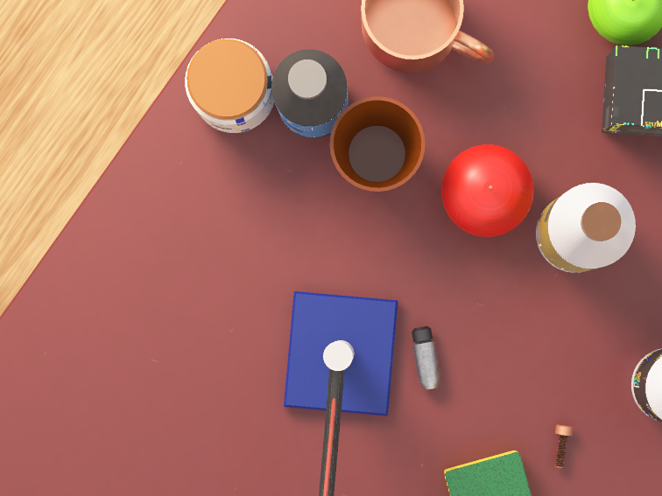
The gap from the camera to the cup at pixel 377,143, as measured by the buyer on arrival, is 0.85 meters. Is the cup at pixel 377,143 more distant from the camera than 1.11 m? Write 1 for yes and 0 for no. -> 0
